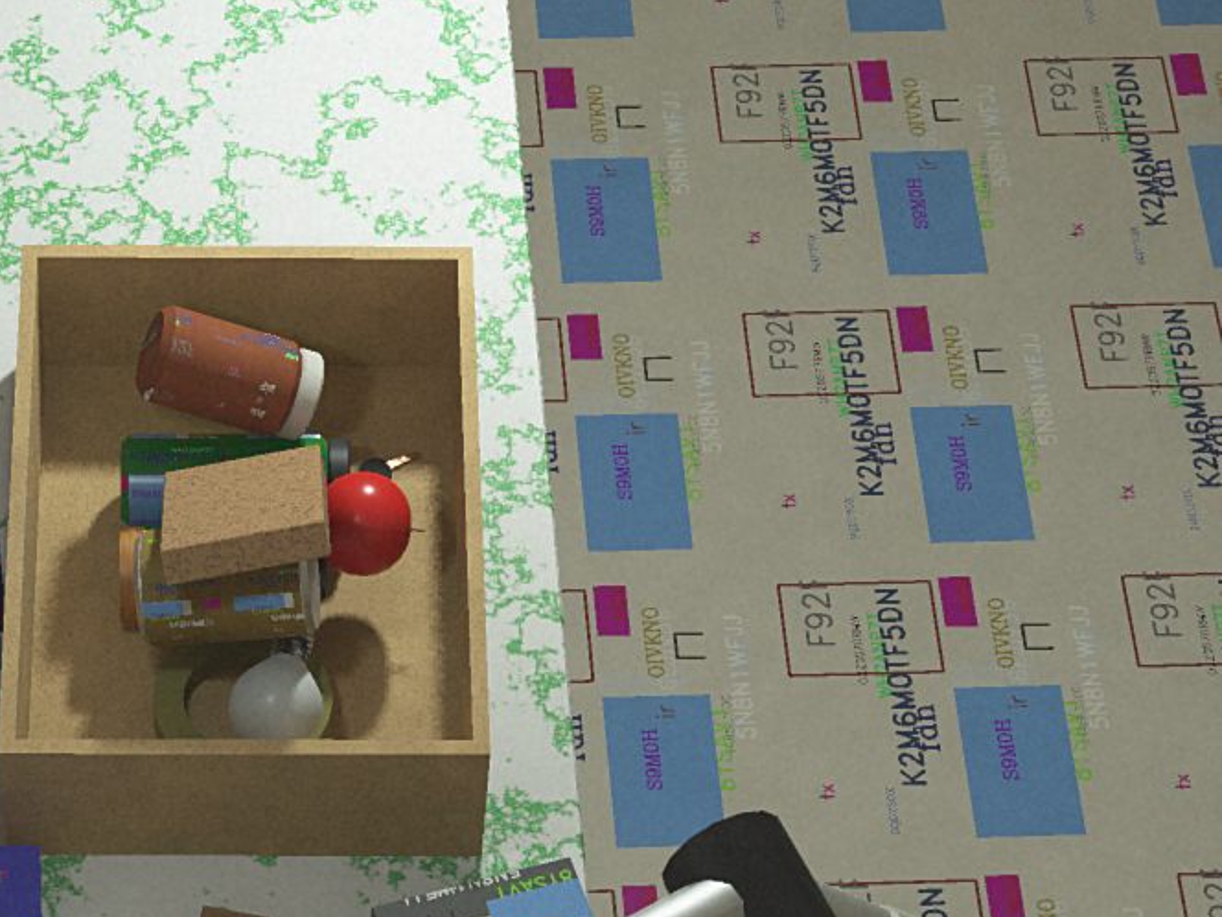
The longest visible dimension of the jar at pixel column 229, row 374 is 0.12 m.
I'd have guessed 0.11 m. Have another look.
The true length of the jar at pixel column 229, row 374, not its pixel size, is 0.12 m.
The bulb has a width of 0.05 m.
